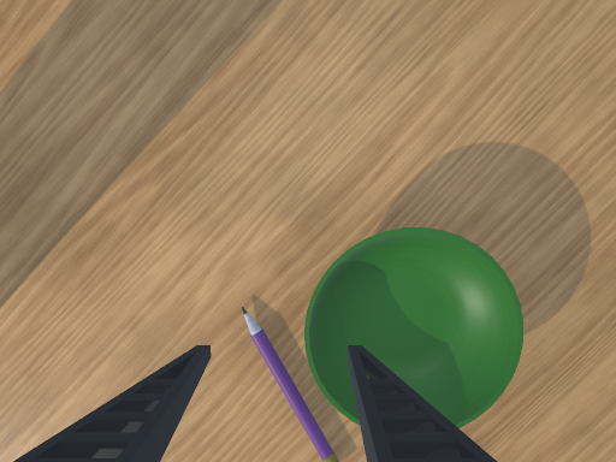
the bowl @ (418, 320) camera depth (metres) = 0.27
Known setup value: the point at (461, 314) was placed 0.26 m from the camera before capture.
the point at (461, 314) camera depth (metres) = 0.26
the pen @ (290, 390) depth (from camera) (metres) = 0.26
